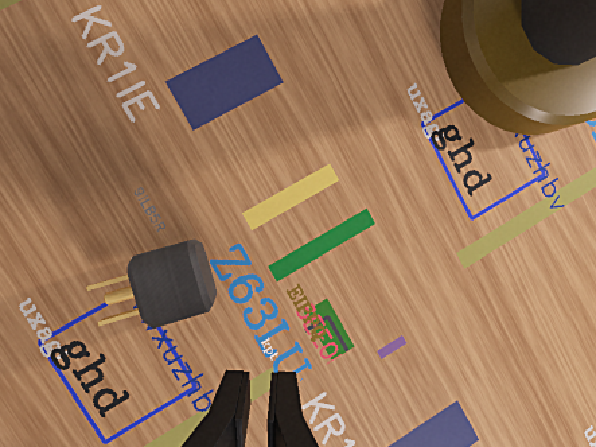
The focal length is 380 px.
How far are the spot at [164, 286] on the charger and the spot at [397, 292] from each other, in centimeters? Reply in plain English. Roughly 10.2cm.
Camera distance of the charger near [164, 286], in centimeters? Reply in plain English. I'd estimate 12cm.
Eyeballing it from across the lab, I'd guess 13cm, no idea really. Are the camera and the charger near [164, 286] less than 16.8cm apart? Yes.
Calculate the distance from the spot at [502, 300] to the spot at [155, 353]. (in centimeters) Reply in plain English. Around 15.9cm, point to point.
